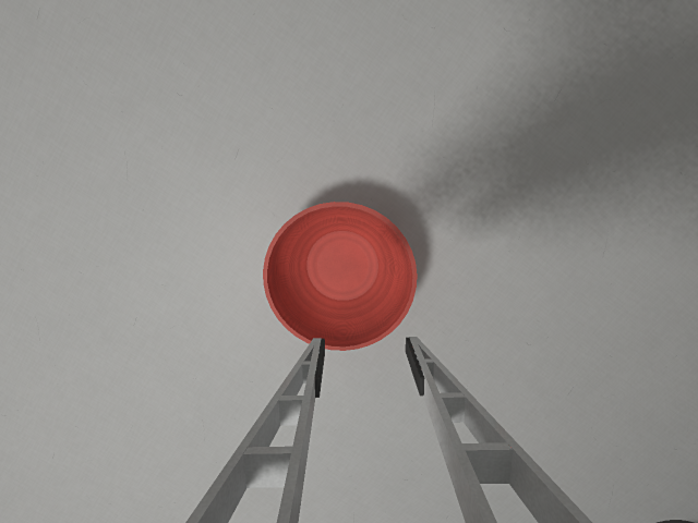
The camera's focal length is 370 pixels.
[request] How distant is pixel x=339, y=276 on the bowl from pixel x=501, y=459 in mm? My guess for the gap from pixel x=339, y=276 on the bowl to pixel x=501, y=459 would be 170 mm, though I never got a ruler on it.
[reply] 208
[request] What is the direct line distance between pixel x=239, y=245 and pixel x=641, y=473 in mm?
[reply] 406
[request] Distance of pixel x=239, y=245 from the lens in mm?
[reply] 296
